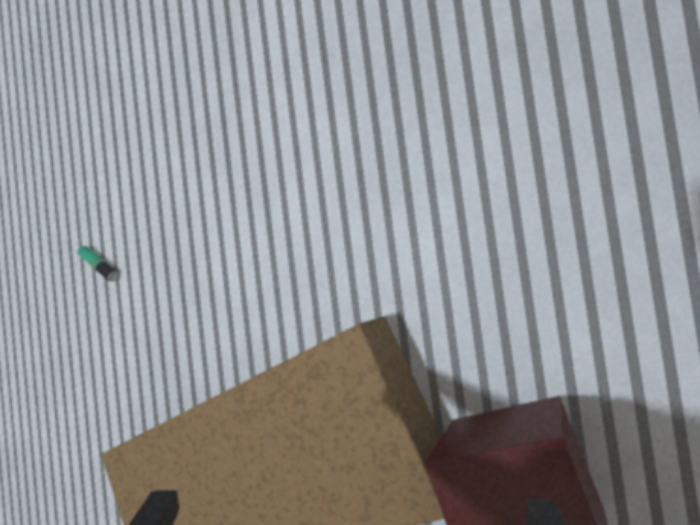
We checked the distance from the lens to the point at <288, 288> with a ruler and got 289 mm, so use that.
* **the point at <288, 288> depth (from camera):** 289 mm
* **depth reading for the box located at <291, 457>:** 240 mm
